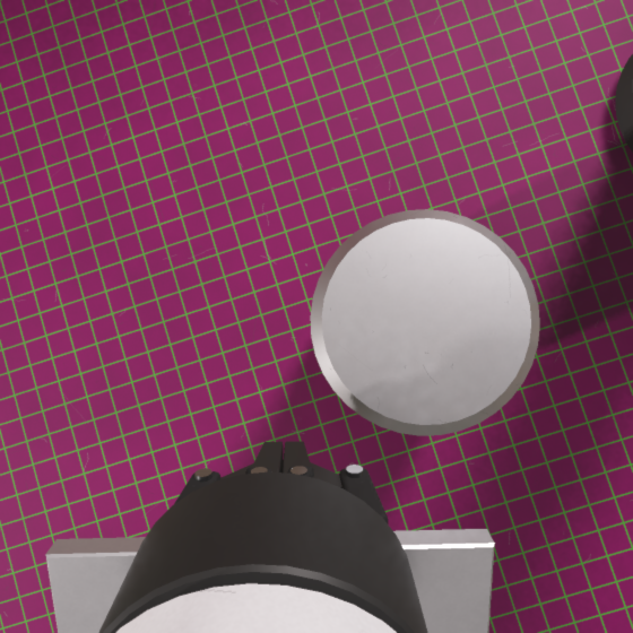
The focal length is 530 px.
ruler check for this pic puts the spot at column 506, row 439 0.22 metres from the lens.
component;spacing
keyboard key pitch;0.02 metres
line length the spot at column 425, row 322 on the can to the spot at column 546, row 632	0.161 metres.
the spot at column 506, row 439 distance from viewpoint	0.22 metres.
